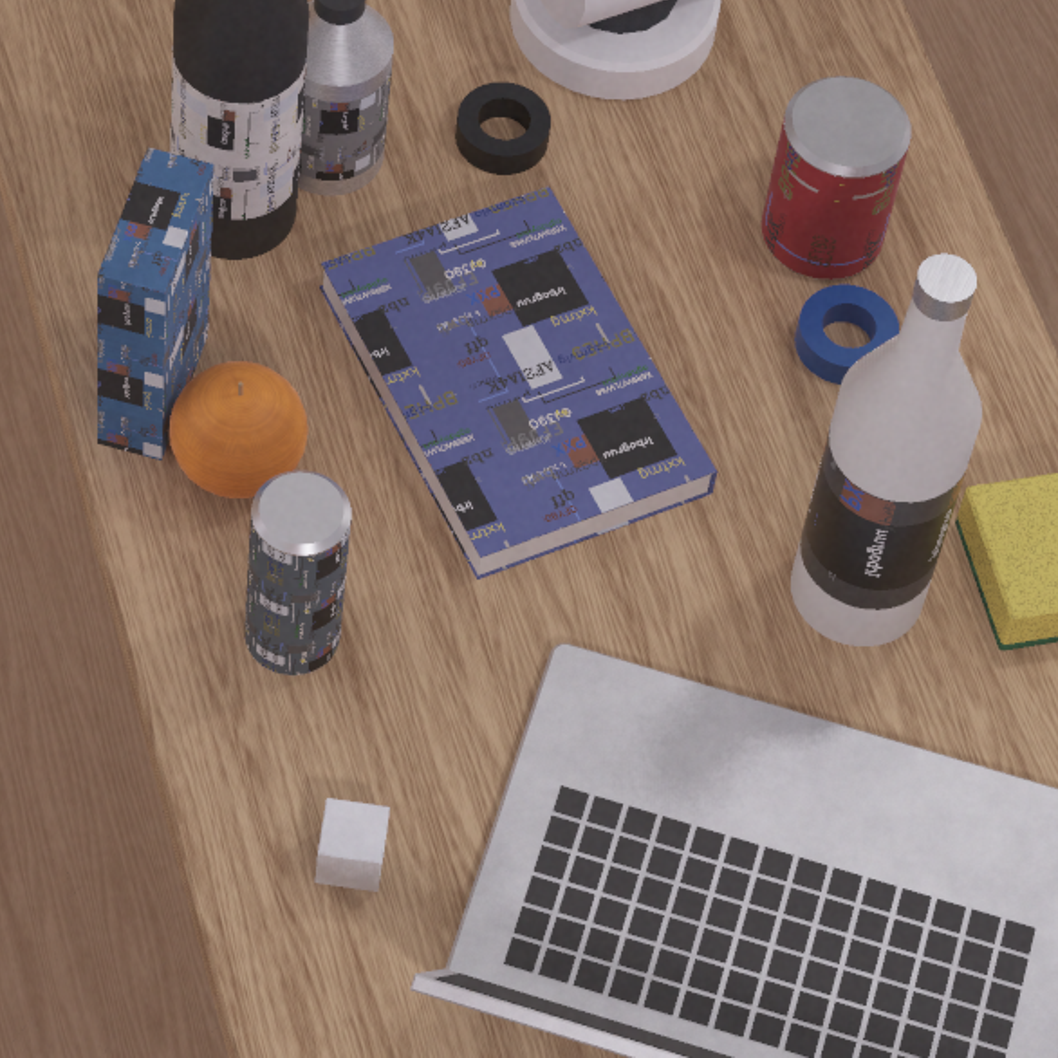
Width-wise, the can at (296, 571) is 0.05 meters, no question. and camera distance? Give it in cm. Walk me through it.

Actual size = 5.0 cm (given)
Edges: (248, 569), (346, 576)
Size in the image = √((346 - 248)² + (576 - 569)²) = 98 px
Focal length ≈ 4040 px
Depth = focal length · actual size / size in the image = 4040 · 5.0 / 98 = 206.1 cm
